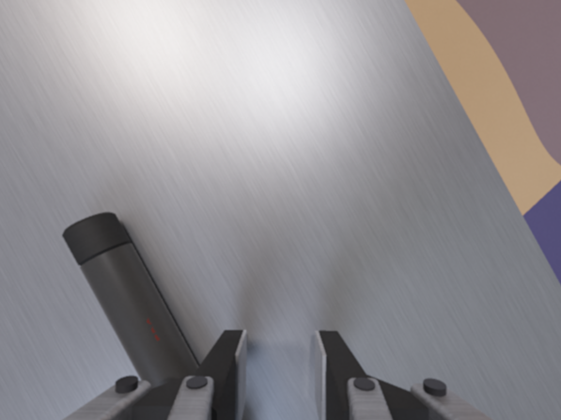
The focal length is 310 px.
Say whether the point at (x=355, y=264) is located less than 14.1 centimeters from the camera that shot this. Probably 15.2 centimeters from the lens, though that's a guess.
Yes
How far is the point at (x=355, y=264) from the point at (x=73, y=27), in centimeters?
13.7 centimeters
